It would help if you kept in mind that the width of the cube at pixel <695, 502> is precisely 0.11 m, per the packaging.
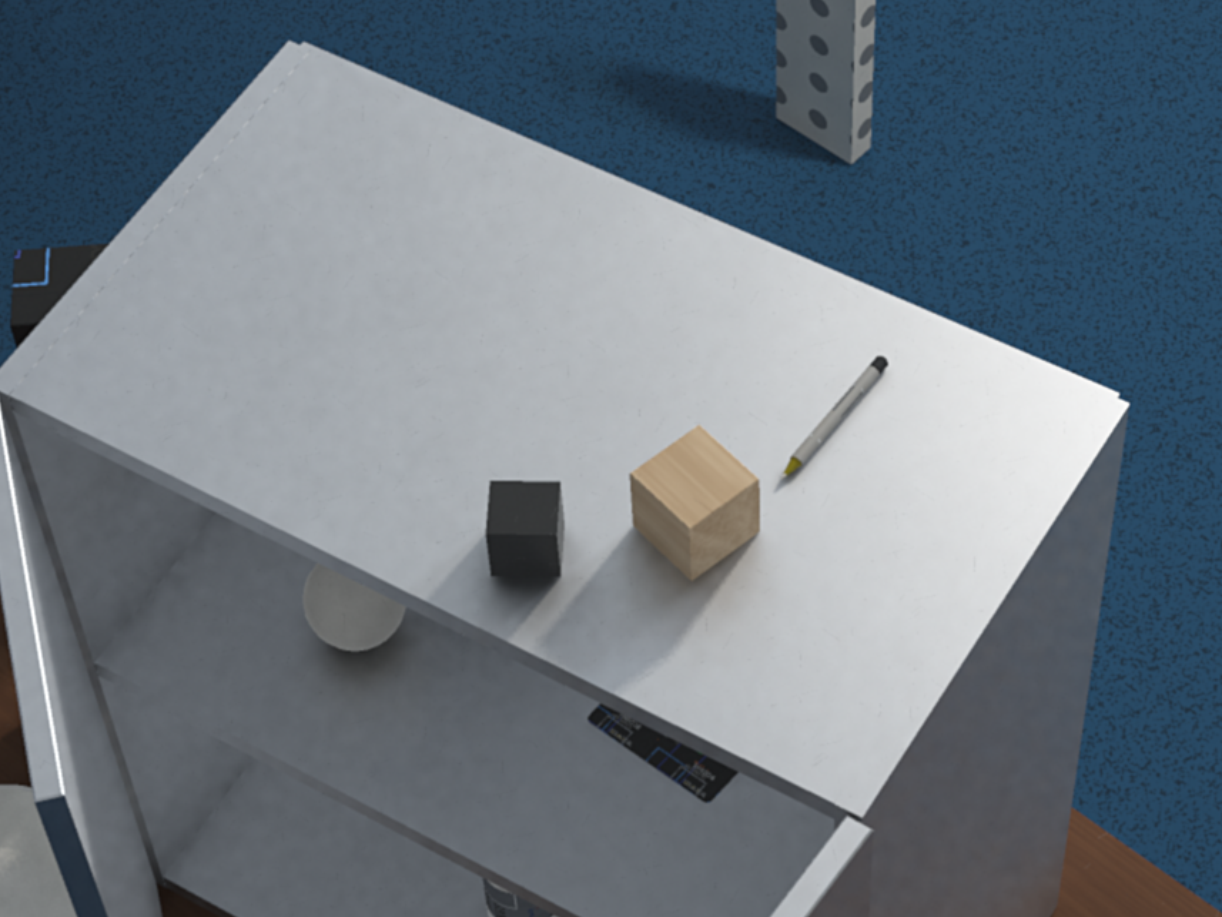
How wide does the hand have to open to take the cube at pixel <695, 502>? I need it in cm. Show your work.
Physical size = 11.0 cm (as stated)
No estimate is needed, so the answer is 11.0 cm.
